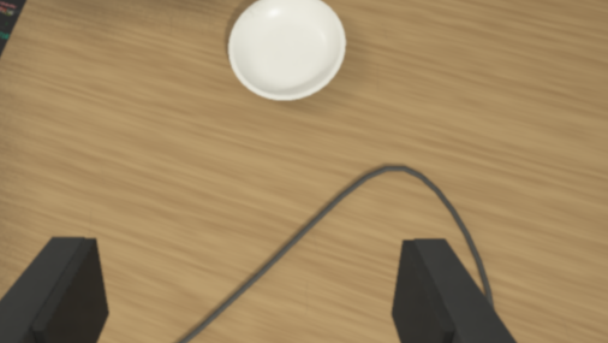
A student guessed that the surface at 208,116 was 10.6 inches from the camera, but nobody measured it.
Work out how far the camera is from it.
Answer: 13.5 inches.
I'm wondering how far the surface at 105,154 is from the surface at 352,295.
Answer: 7.6 inches.
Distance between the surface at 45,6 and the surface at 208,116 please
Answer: 6.2 inches.
